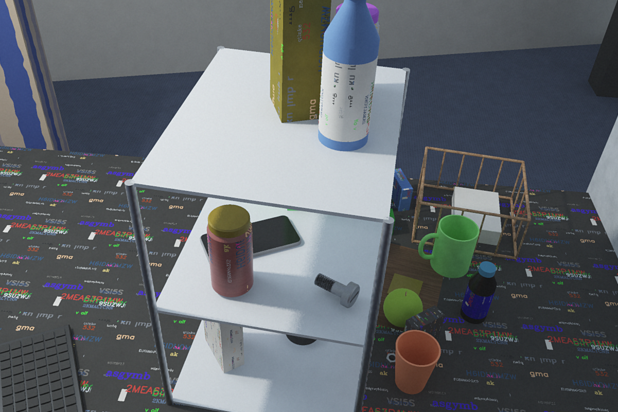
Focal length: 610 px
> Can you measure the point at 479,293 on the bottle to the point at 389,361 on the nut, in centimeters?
21.3cm
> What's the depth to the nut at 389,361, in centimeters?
111.5cm
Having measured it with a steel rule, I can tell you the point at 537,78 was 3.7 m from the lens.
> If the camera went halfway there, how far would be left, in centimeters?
185cm
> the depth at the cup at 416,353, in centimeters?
108.4cm
